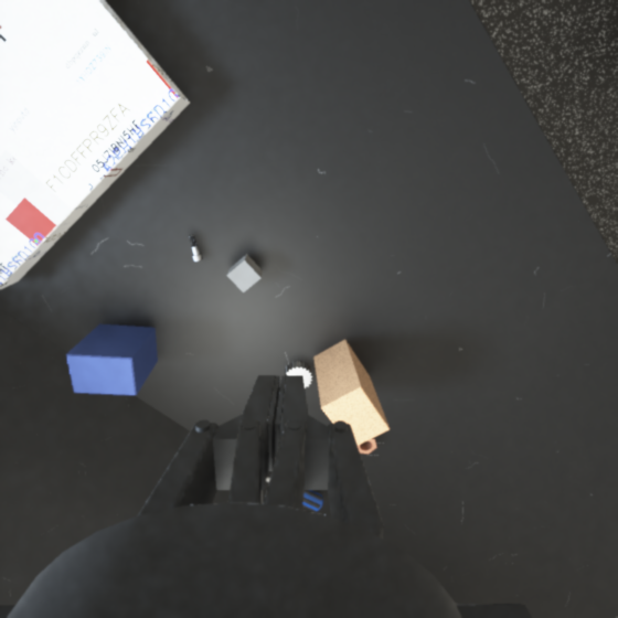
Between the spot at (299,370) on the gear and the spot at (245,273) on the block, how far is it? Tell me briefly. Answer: I'd say 5.1 inches.
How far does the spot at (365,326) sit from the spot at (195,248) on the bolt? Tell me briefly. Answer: Estimated: 7.8 inches.
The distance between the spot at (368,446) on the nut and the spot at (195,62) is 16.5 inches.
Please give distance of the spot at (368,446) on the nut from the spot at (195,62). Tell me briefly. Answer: It comes to 16.5 inches.
